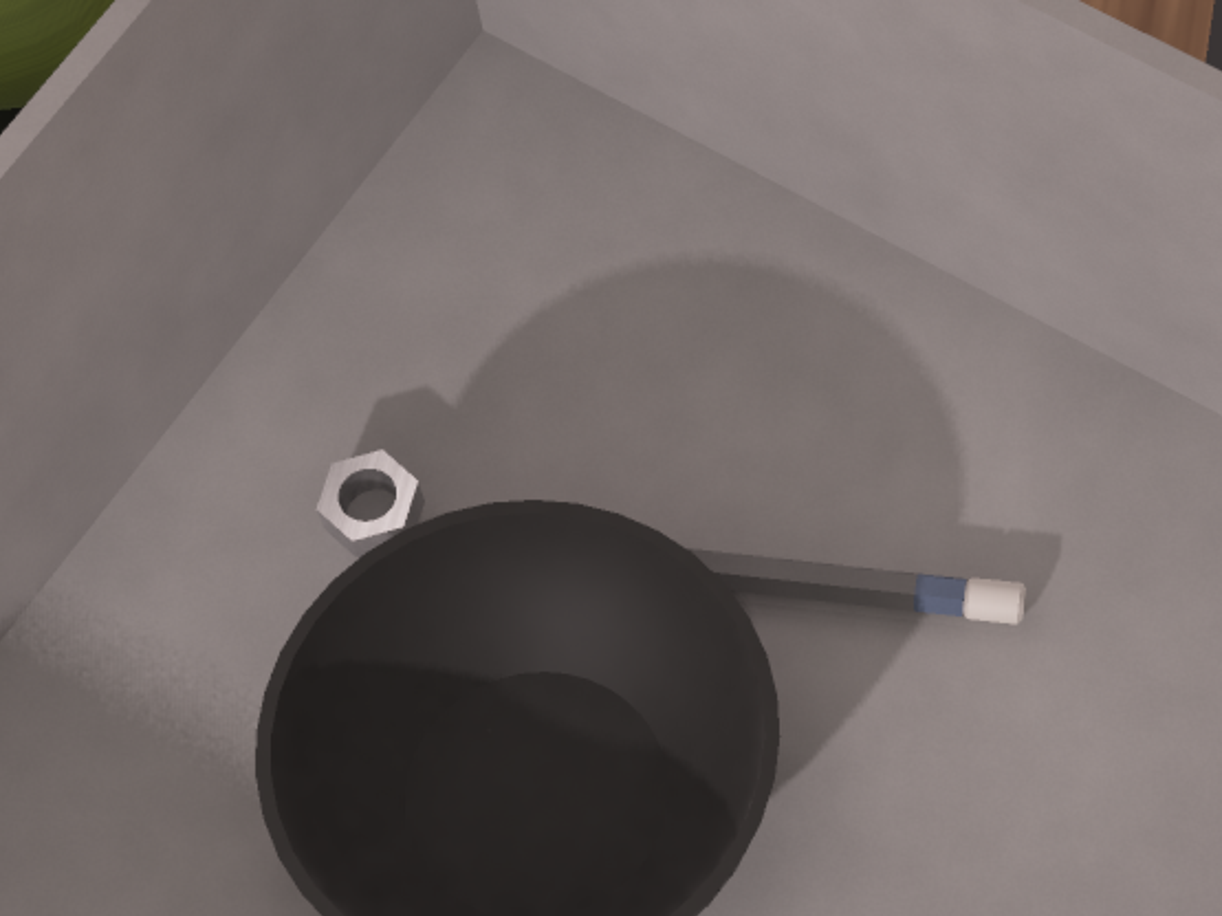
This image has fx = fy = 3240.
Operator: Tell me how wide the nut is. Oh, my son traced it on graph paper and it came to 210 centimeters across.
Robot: 210 centimeters can't be right. It looks like about 2.1 centimeters.
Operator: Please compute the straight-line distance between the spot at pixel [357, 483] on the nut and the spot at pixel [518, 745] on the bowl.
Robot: 7.1 centimeters
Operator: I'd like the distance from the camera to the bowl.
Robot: 67.3 centimeters
